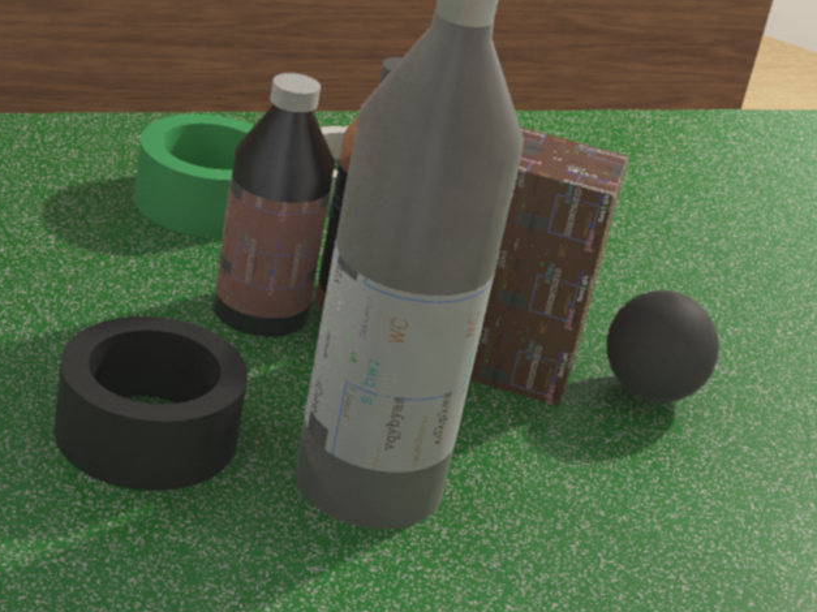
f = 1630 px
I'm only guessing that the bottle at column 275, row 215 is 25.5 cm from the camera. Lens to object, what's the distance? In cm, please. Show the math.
True size ~ 17.6 cm
Edge pixels: (258, 334), (297, 74)
Apparent size = sqrt((297 - 258)**2 + (334 - 74)**2) = 263 px
Depth = focal length * true size / apparent size = 1630 * 17.6 / 263 = 109.1 cm
